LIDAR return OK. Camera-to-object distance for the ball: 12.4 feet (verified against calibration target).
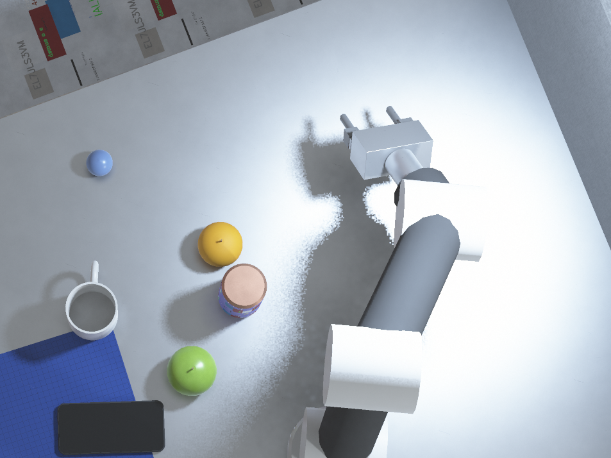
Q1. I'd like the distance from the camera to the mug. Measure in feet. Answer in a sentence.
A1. It's 12.4 feet away.

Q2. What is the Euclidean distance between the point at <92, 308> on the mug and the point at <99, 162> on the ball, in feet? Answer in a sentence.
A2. I get 0.9 feet.

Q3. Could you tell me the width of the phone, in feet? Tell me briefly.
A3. 0.3 feet wide.

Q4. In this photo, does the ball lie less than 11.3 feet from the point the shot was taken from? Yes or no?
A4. No.

